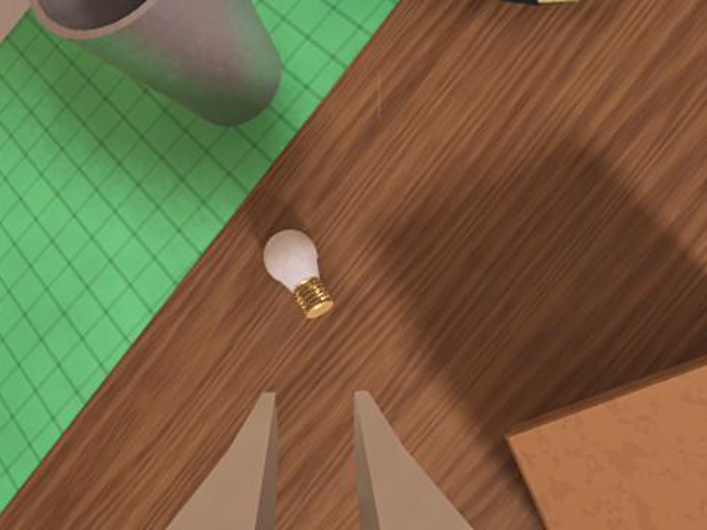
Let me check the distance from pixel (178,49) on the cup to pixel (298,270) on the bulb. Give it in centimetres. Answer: 9 cm
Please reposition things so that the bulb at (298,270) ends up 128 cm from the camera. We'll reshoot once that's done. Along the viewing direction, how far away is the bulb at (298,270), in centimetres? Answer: 23 cm
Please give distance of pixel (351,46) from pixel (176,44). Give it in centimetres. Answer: 9 cm
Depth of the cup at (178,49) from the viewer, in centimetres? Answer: 20 cm
